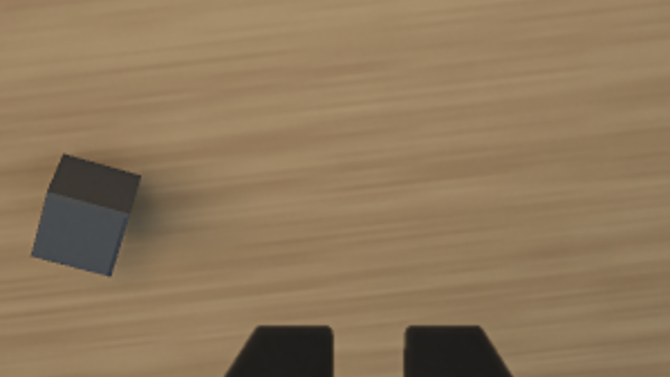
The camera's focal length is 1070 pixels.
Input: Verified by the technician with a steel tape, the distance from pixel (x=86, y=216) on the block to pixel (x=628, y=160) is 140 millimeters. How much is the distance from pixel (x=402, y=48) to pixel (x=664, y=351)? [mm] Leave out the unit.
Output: 128
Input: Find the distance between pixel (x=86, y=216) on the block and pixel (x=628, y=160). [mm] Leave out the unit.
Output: 140
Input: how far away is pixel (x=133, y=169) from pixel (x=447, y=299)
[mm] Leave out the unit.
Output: 95
